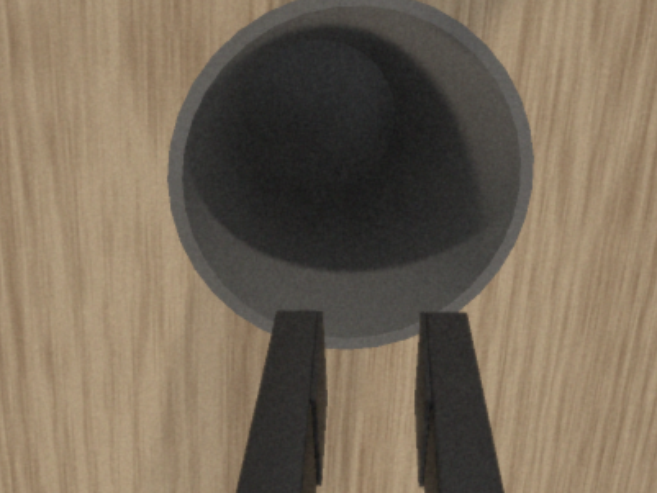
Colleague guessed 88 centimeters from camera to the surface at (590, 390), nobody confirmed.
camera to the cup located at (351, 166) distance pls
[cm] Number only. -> 24.6
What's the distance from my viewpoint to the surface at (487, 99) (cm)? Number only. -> 16.3
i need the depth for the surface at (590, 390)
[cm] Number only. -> 29.2
